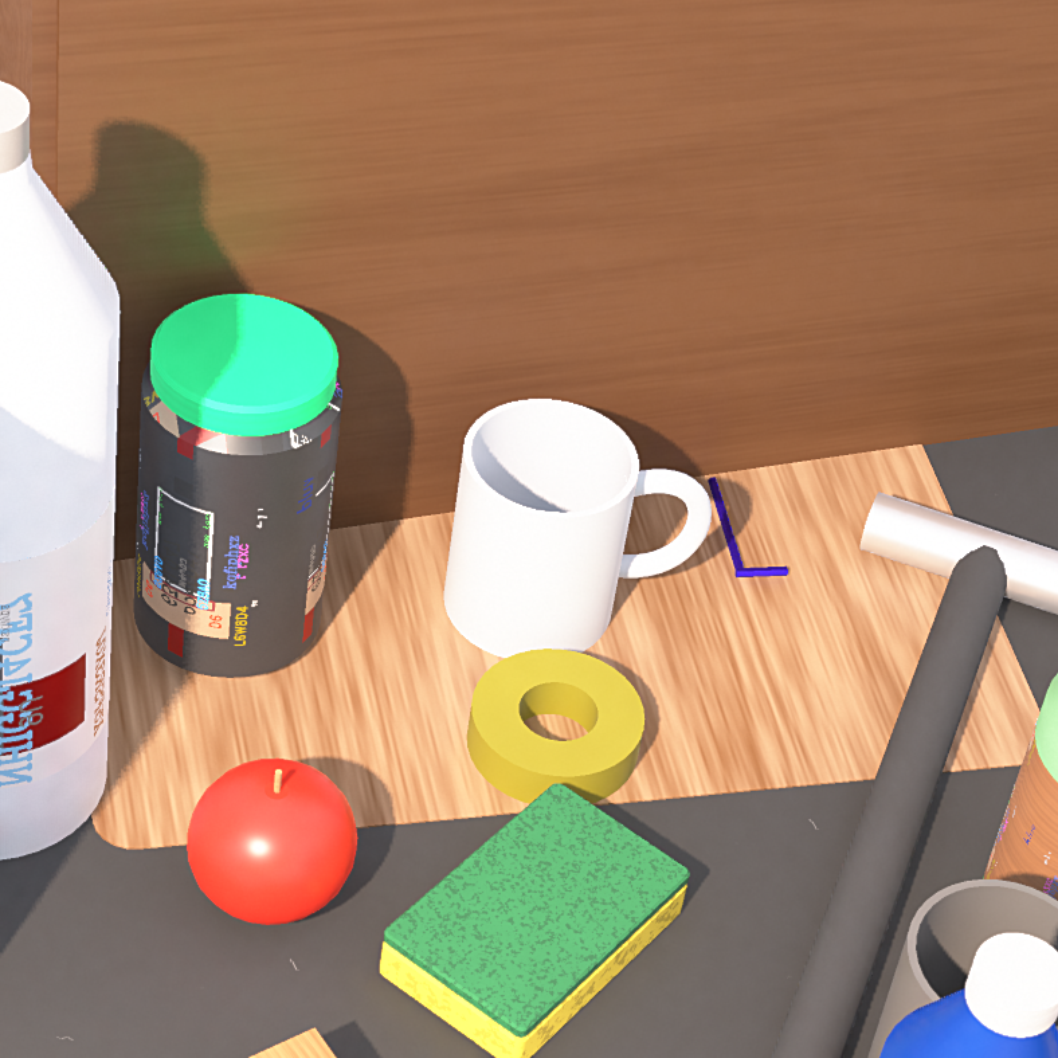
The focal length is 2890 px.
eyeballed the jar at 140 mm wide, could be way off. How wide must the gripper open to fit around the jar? about 73 mm
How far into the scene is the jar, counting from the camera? about 1085 mm
